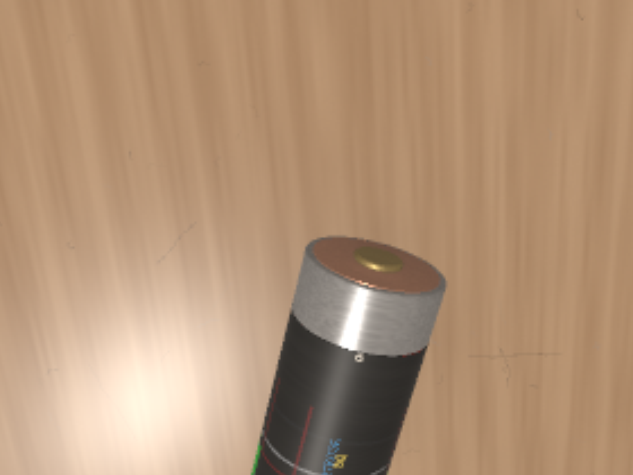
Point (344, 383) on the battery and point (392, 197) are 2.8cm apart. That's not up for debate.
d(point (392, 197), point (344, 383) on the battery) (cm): 2.8
